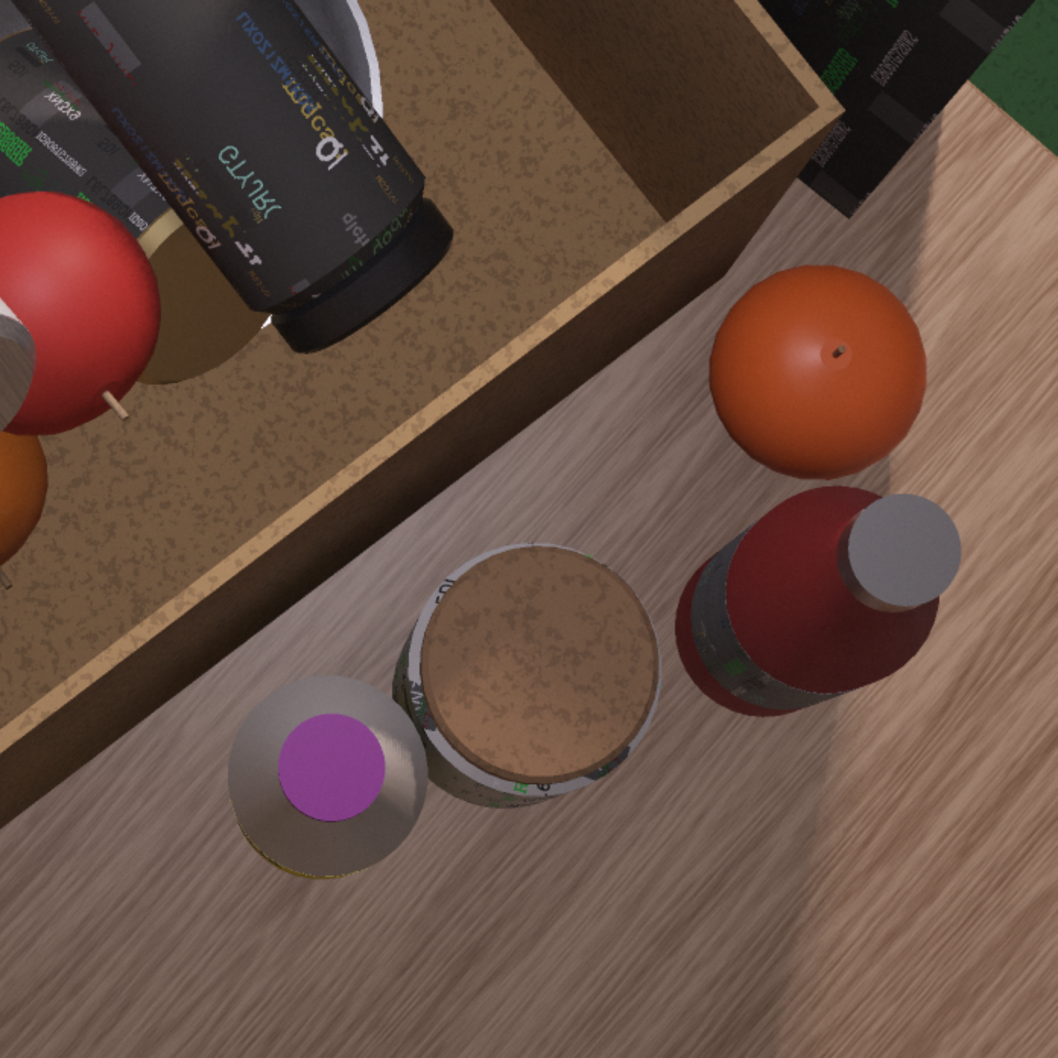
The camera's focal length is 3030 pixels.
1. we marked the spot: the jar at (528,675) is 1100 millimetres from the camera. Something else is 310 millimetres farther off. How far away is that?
1410 millimetres
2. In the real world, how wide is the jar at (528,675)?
96 millimetres
